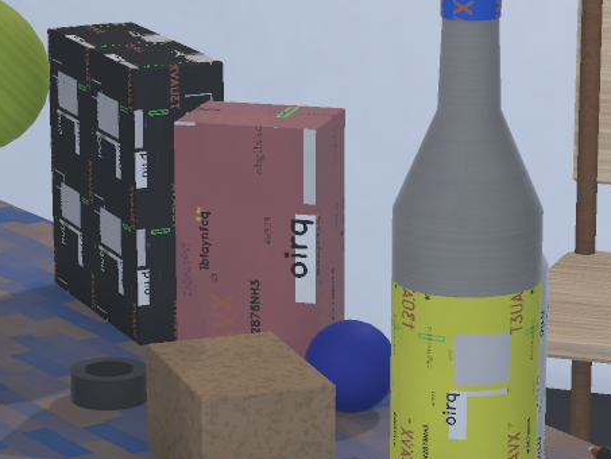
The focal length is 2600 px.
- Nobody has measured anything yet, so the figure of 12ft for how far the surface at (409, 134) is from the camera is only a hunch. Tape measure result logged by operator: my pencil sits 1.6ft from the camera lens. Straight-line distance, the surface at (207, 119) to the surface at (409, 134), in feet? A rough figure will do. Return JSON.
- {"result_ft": 9}
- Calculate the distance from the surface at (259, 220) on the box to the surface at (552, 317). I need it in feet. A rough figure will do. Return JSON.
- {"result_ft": 6}
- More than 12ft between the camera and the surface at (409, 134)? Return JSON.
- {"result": true}
